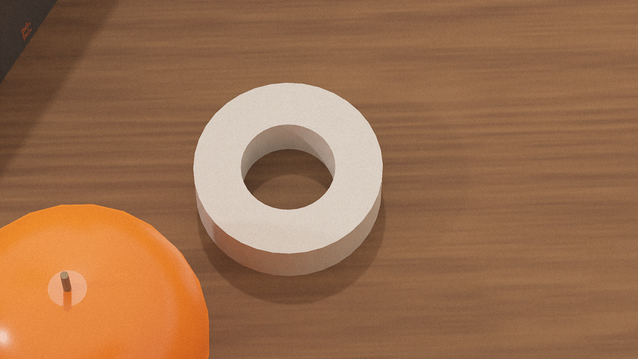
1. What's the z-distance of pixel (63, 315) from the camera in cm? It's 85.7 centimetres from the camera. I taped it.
The depth is 85.7 centimetres.
